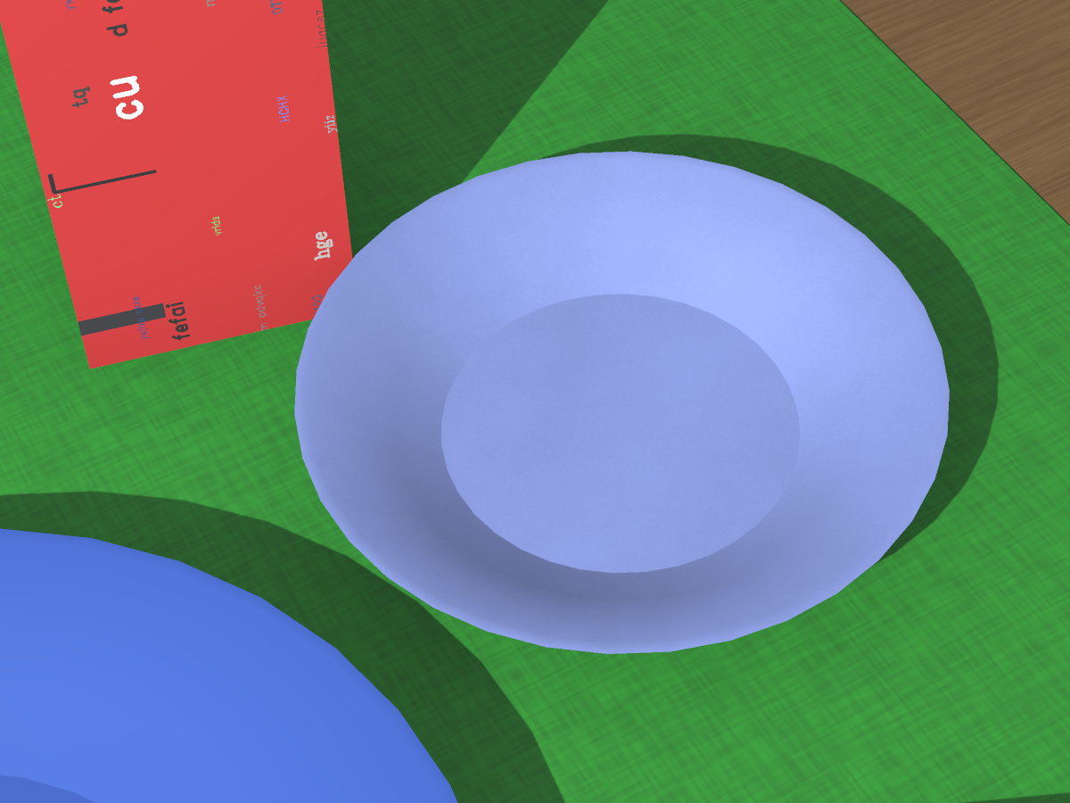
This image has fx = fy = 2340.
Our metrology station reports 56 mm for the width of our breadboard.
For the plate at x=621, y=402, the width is 159 mm.
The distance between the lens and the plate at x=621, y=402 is 595 mm.
